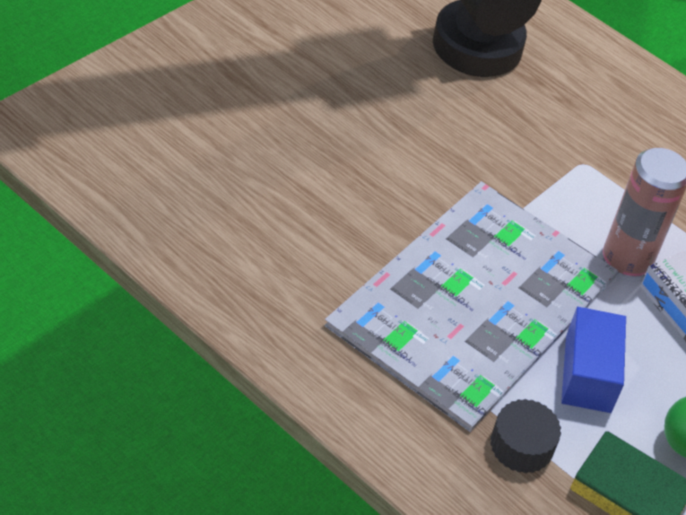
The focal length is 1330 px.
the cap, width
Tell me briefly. Width-wise, the cap comes in at 0.055m.
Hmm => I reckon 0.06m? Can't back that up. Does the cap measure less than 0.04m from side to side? No
